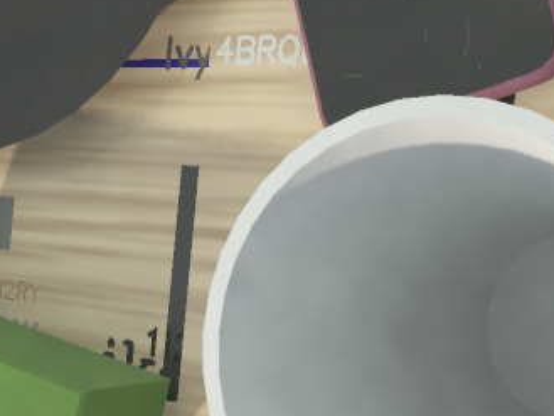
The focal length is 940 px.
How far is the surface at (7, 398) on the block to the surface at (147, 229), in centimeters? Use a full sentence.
The surface at (7, 398) on the block and the surface at (147, 229) are 6.7 cm apart.

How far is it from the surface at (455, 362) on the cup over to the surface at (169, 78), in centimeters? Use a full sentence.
The 3D distance between the surface at (455, 362) on the cup and the surface at (169, 78) comes to 13.6 cm.

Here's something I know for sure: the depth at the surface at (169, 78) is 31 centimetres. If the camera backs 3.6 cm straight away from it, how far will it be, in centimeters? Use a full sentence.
It works out to 34.6 cm.

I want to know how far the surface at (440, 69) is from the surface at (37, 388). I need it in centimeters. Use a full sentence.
The surface at (440, 69) and the surface at (37, 388) are 14.6 cm apart.

